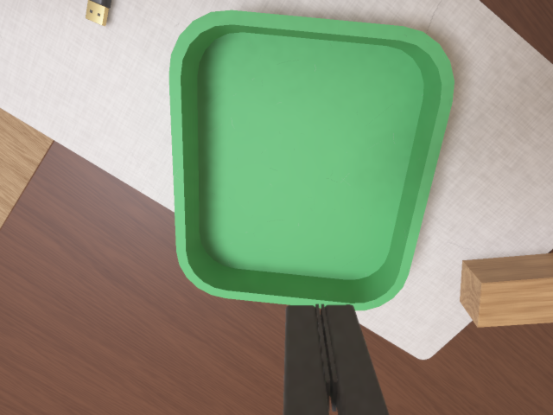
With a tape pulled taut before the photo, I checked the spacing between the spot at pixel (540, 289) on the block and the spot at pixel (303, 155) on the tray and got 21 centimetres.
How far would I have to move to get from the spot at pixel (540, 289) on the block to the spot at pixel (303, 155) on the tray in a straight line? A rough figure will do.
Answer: 21 centimetres
